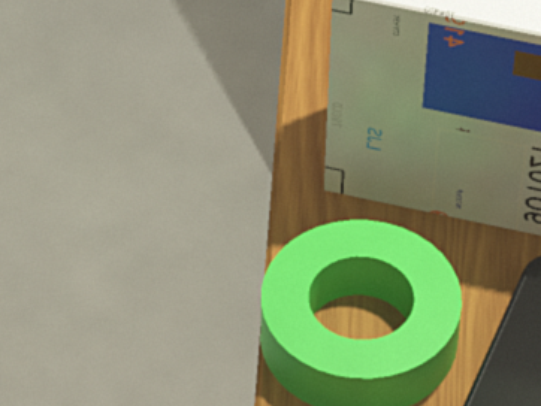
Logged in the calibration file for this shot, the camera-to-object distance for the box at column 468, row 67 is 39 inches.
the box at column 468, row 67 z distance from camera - 39 inches.
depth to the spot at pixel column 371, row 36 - 39 inches.
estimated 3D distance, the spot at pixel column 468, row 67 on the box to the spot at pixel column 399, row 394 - 4 inches.
